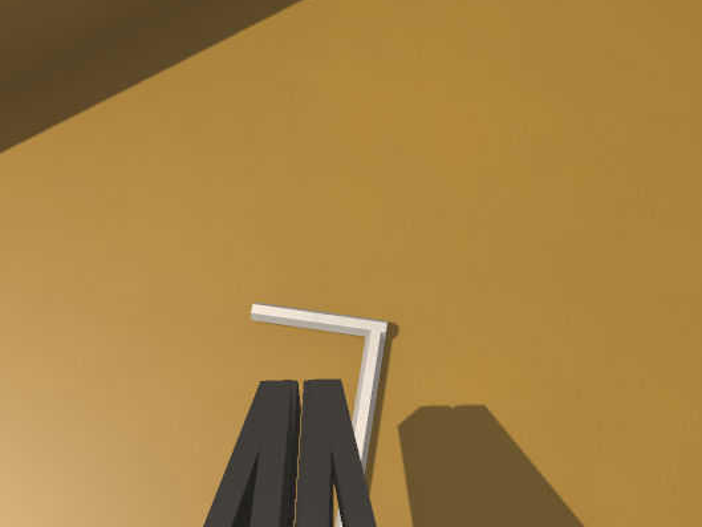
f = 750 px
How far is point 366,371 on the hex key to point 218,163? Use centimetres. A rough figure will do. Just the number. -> 6
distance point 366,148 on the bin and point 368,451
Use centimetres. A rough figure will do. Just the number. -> 6
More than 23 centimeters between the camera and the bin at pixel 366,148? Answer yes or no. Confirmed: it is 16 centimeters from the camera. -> No
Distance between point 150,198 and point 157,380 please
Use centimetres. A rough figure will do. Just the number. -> 4
